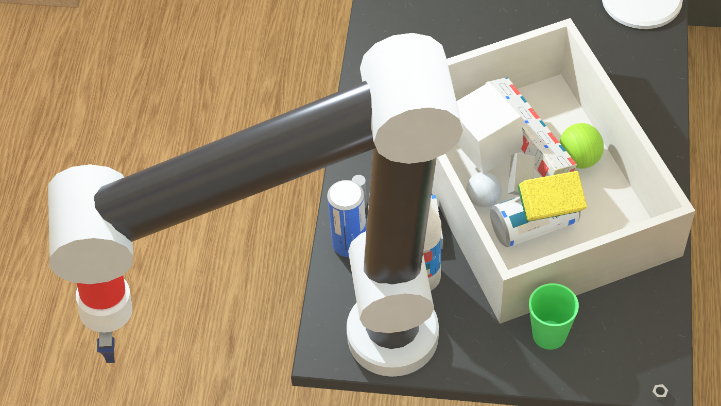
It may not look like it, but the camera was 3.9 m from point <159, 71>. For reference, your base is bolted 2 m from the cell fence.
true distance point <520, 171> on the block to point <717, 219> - 1.3 m
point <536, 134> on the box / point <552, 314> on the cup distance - 0.3 m
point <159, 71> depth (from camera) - 3.9 m
